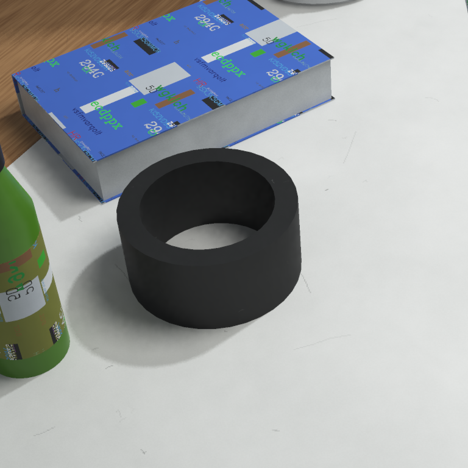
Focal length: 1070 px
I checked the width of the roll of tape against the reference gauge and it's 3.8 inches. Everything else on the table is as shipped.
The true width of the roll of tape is 3.8 inches.
